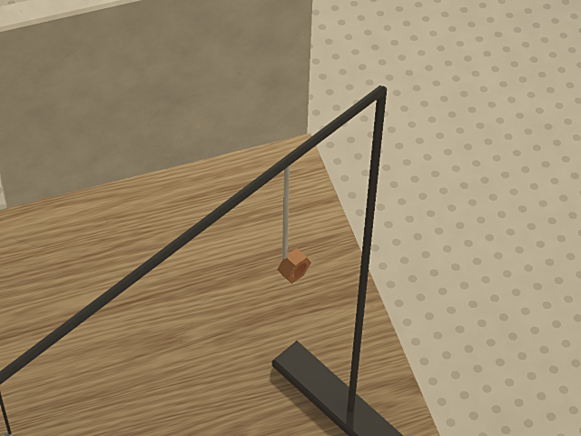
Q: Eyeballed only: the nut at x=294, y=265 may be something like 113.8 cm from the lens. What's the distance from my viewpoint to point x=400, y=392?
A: 133.6 cm
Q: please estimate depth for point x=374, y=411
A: 131.1 cm
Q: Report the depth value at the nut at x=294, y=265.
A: 102.2 cm
